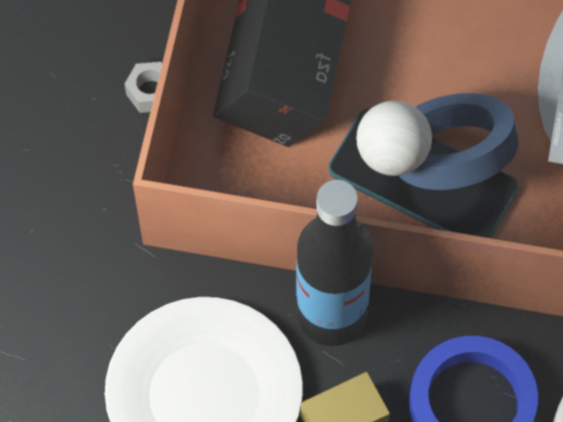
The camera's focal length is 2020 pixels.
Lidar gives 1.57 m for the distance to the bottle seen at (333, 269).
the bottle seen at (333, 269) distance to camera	1.57 m
